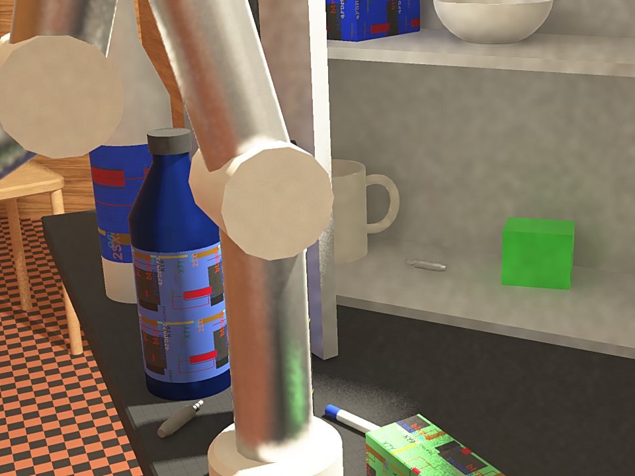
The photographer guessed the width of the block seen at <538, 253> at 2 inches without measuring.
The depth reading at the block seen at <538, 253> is 33.9 inches.
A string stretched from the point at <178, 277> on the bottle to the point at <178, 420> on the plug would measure 3.9 inches.
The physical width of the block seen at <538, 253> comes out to 2.6 inches.
